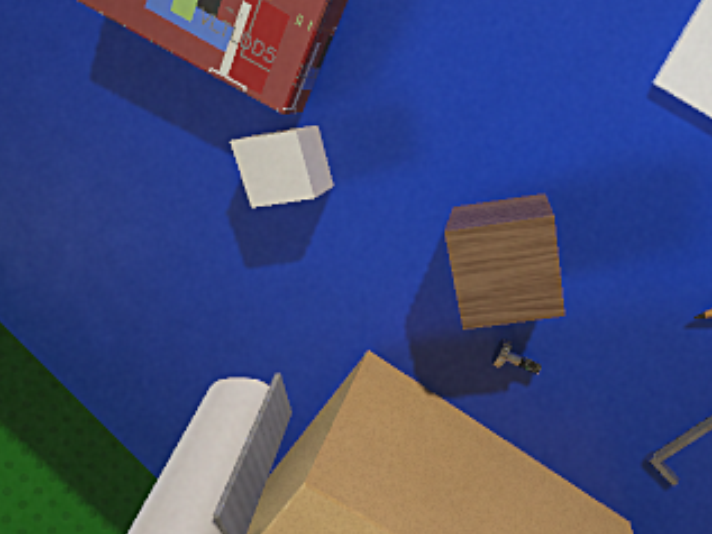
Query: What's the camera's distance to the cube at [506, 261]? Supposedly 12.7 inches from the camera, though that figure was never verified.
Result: 6.7 inches.
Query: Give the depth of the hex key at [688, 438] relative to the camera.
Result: 8.1 inches.
